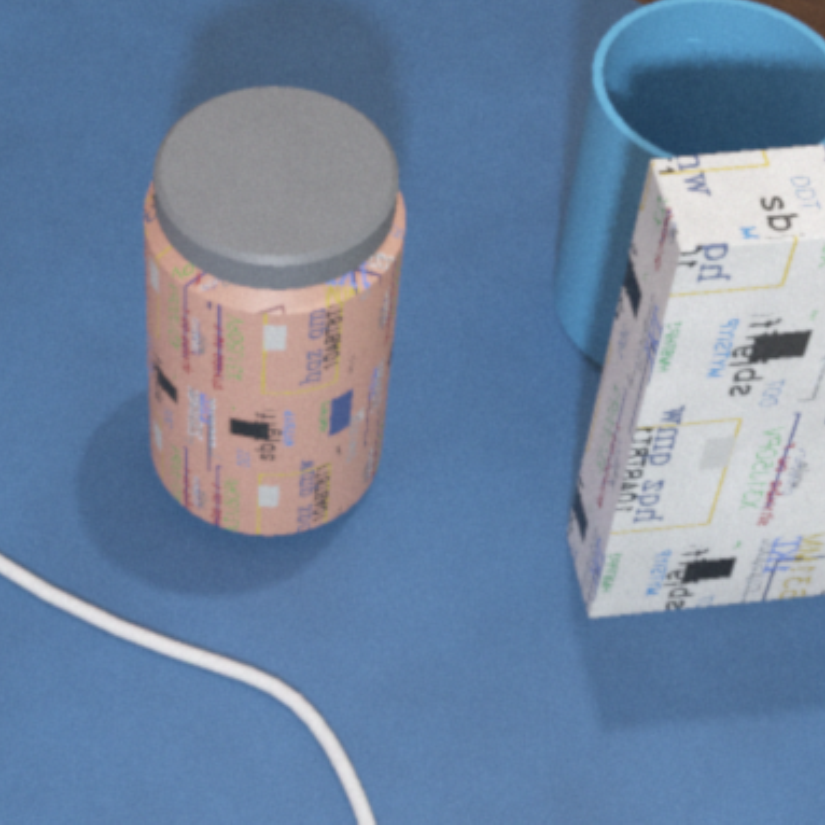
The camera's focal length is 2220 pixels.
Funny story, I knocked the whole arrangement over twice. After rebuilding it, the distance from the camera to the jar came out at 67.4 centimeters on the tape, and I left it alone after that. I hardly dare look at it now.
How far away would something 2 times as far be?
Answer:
That comes to 134.8 centimeters.
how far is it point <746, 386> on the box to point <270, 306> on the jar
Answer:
14.3 centimeters
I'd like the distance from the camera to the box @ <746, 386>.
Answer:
That's 65.9 centimeters.
